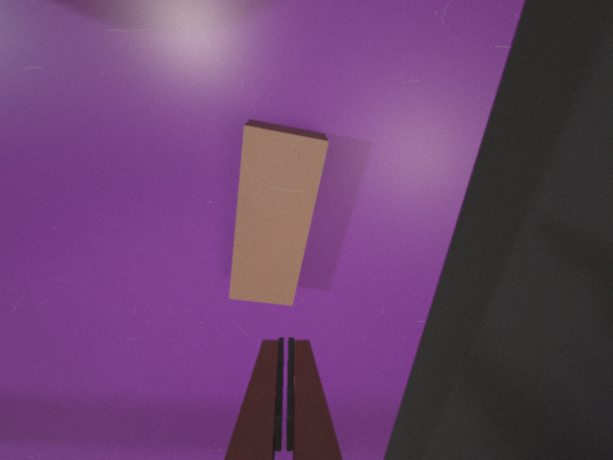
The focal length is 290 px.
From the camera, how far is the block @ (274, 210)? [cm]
13.3
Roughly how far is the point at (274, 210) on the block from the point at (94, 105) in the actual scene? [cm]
8.9
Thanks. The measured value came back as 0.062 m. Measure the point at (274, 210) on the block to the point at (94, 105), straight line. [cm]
6.2
